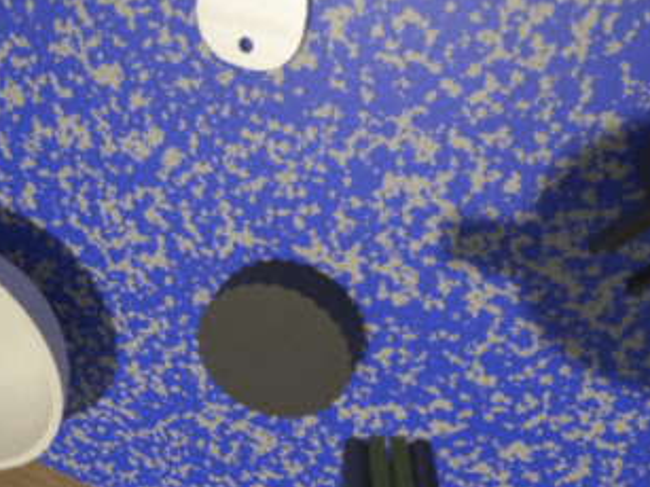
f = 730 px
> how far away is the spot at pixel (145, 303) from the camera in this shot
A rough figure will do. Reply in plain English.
I'd say 0.22 m.
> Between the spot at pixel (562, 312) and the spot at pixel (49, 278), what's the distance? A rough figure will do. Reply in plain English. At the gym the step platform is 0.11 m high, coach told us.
Somewhere around 0.15 m.
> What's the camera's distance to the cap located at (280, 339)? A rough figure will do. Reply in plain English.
Its depth is about 0.2 m.
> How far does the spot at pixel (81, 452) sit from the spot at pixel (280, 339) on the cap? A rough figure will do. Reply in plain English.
About 0.11 m, straight-line.
